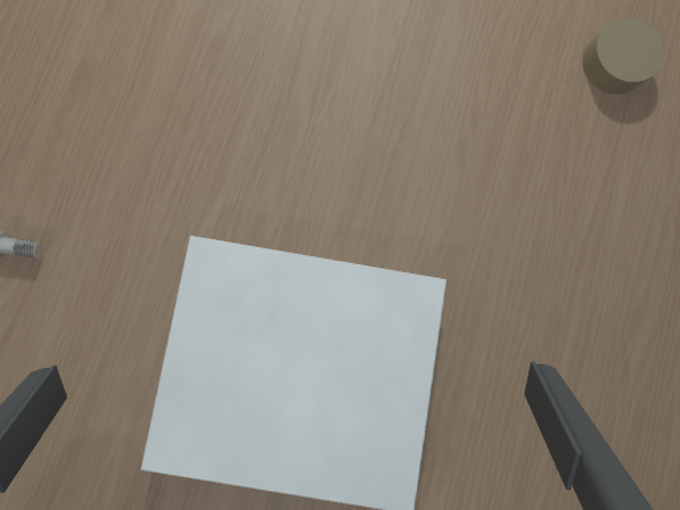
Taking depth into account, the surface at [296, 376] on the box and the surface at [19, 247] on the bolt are 21.8cm apart.
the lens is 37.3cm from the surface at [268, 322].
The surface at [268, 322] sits 37.3cm from the camera.
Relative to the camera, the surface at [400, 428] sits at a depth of 36.7cm.
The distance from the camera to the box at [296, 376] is 36.9cm.
